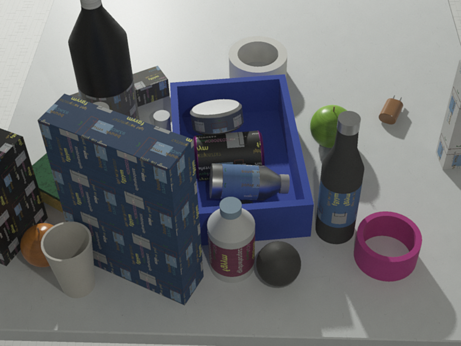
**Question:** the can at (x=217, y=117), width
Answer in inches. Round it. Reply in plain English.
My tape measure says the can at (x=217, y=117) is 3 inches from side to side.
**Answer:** According to the information above, 3 inches.

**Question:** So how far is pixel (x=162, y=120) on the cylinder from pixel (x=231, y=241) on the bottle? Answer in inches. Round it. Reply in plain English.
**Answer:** 12 inches

